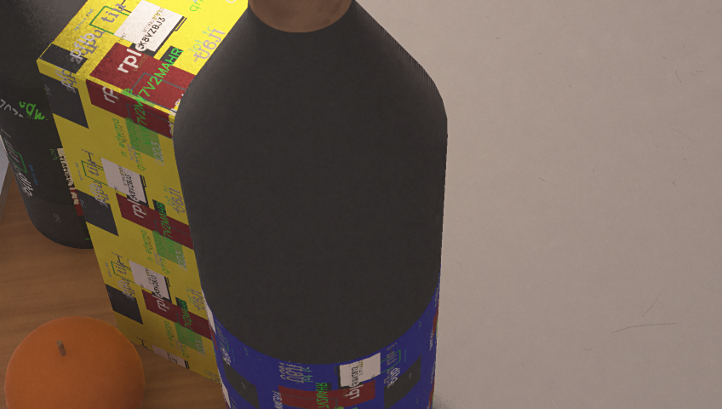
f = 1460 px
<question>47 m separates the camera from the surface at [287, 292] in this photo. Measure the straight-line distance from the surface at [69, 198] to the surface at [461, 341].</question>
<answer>My estimate is 19.5cm.</answer>
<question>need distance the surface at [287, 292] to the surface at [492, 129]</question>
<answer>About 31.2cm.</answer>
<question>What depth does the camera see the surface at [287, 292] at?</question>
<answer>47 m can't be right. It looks like about 46.7cm.</answer>
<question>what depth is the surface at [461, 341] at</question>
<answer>Around 68.7cm.</answer>
